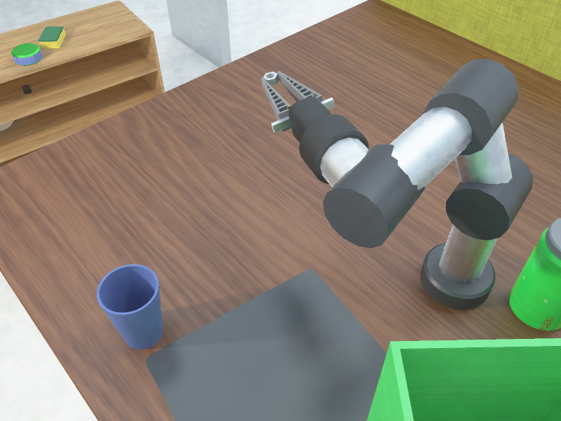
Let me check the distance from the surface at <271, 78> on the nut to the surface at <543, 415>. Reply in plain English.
The 3D distance between the surface at <271, 78> on the nut and the surface at <543, 415> comes to 53.6 cm.

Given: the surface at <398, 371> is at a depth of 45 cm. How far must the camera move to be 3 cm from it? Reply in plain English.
That comes to 42 cm.

